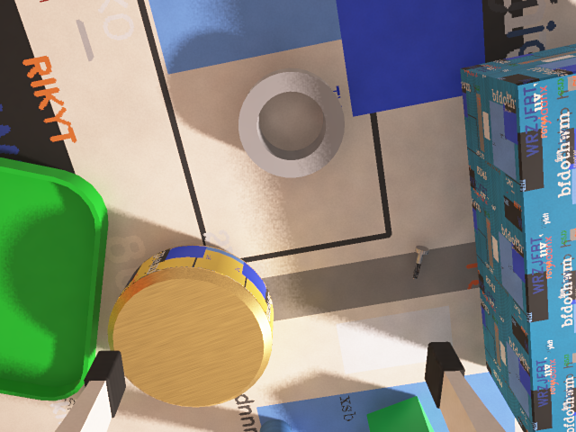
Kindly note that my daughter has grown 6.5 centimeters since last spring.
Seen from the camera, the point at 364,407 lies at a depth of 32 centimeters.
